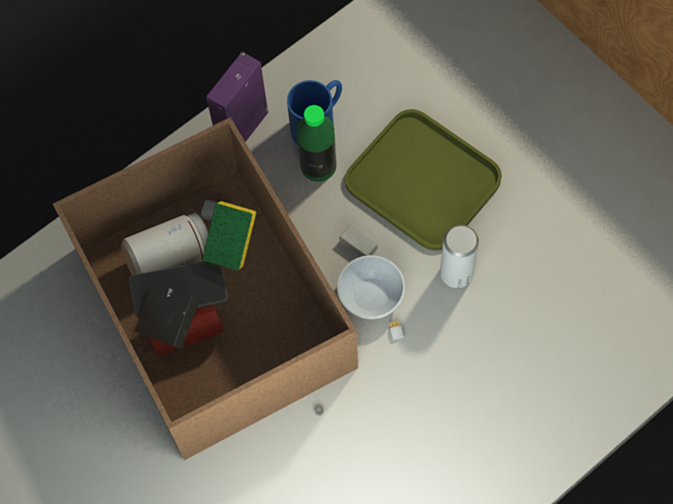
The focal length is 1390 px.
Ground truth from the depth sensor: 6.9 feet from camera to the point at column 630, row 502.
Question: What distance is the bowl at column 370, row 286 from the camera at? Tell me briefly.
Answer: 5.3 feet from the camera.

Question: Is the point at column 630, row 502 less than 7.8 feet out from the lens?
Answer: Yep.

